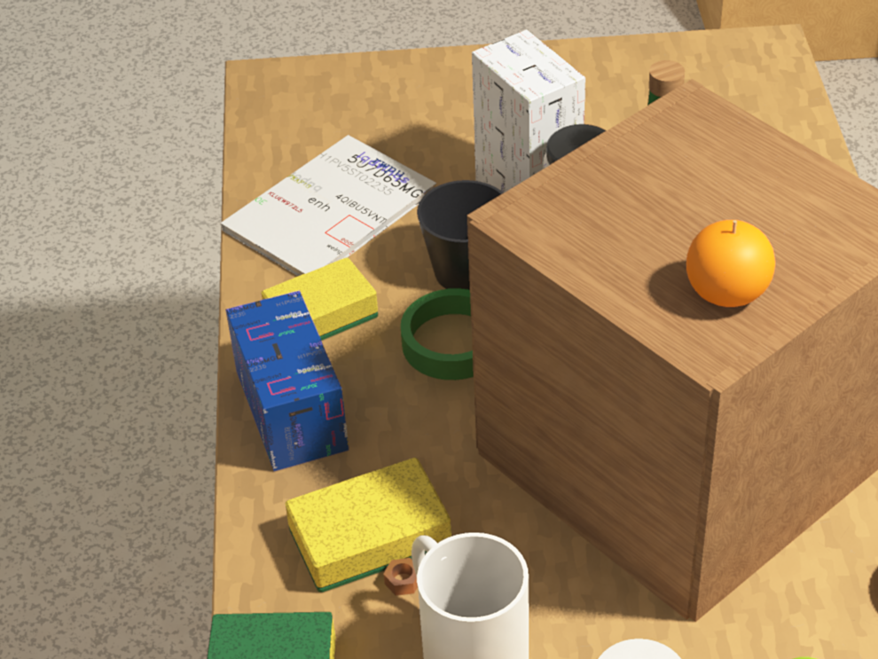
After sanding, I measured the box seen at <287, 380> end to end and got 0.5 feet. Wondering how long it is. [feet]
0.5 feet
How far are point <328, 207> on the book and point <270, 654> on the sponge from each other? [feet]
1.9 feet
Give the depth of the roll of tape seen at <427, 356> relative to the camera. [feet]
5.2 feet
